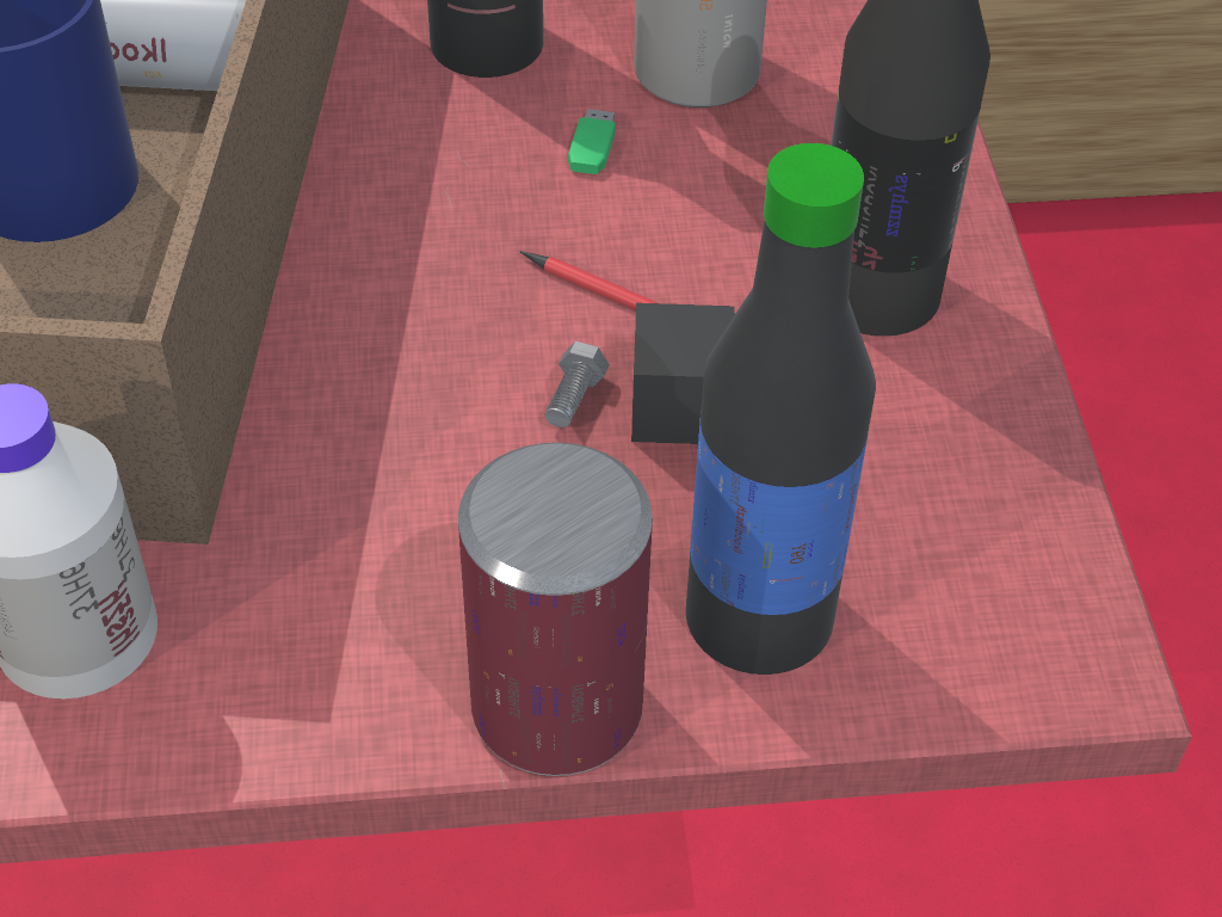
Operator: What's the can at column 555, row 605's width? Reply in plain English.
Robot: Width-wise, the can at column 555, row 605 comes in at 6.3 centimeters.
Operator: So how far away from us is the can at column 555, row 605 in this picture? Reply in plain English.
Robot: The depth of the can at column 555, row 605 is 63.1 centimeters.
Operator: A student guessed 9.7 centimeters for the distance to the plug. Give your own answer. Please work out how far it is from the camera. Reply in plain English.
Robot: The plug sits 94.3 centimeters from the camera.
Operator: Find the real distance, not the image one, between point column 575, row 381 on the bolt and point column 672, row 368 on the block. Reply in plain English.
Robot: The distance from point column 575, row 381 on the bolt to point column 672, row 368 on the block is 5.3 centimeters.
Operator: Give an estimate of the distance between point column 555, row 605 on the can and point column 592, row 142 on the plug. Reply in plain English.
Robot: The Euclidean distance from point column 555, row 605 on the can to point column 592, row 142 on the plug measures 37.4 centimeters.
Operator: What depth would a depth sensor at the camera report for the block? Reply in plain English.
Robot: The block sits 79.7 centimeters from the camera.
